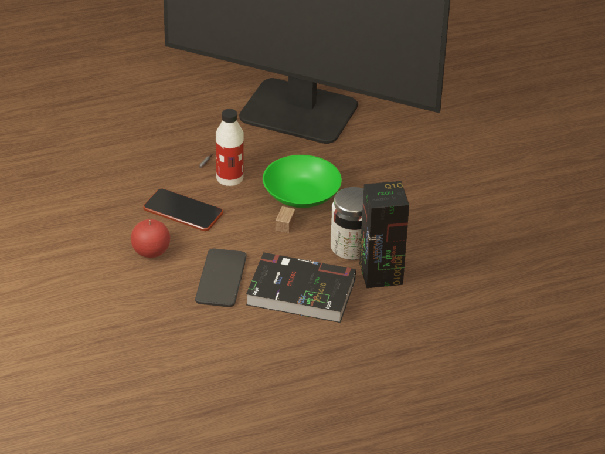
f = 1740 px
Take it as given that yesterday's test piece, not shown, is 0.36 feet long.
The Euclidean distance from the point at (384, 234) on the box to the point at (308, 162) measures 1.3 feet.
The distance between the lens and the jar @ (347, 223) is 10.7 feet.
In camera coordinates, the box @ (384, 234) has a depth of 10.5 feet.
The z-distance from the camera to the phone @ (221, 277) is 10.7 feet.
